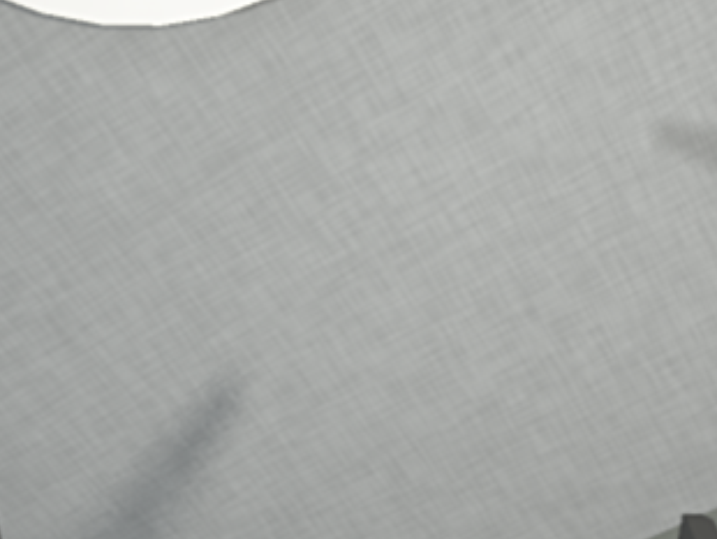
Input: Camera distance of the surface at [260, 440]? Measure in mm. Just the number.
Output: 416
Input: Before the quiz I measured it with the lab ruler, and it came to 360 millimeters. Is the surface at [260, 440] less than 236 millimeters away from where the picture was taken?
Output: Nope
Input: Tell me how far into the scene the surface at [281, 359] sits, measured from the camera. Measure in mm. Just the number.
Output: 345
